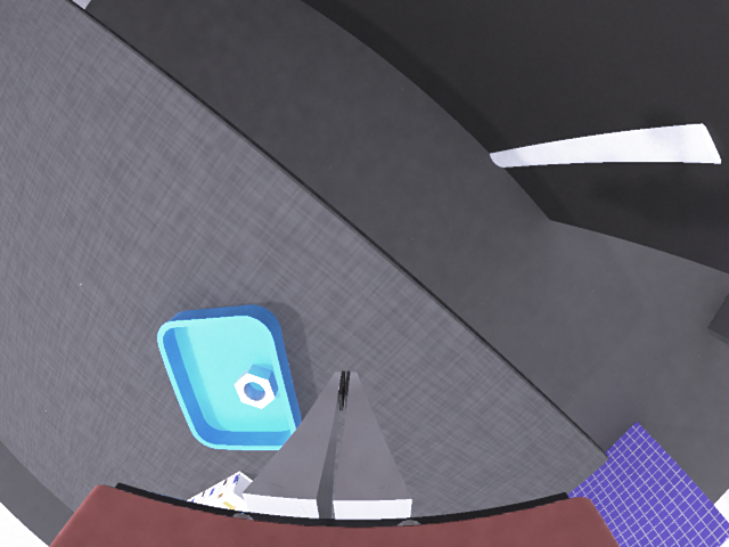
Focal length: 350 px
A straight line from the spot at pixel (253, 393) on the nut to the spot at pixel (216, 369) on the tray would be 4.1 centimetres long.
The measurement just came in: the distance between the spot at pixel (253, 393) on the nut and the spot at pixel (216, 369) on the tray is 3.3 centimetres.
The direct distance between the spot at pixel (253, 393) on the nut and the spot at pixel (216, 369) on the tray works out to 3.3 centimetres.
